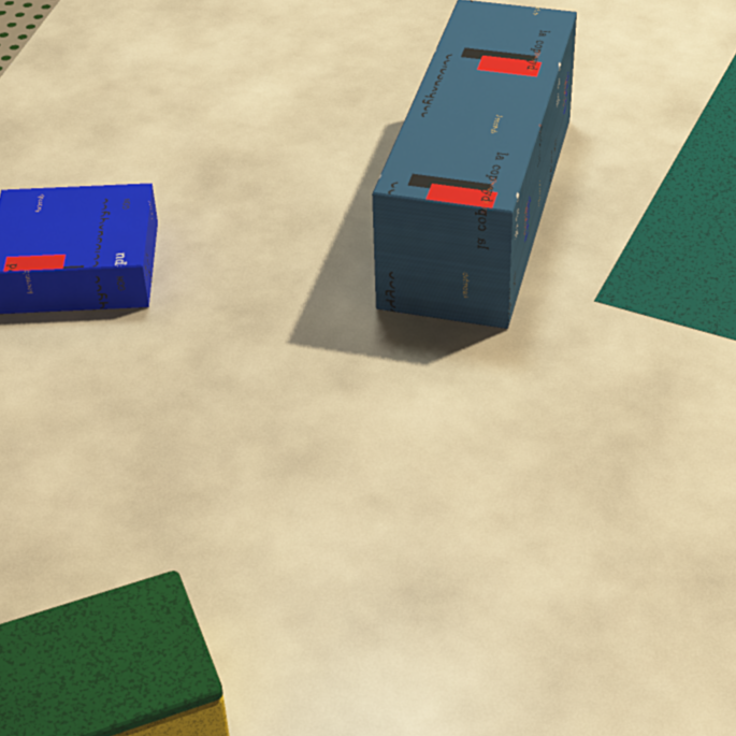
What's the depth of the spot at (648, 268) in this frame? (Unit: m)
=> 0.839m
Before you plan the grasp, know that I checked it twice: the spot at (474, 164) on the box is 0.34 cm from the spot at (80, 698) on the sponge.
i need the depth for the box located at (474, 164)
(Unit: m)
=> 0.783m
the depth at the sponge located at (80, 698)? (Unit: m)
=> 0.599m
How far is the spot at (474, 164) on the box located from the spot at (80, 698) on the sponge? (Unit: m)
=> I think there's been a mix-up: it looks like 0.336m, not 0.34 cm.
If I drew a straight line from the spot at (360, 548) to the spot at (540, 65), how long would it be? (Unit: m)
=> 0.306m
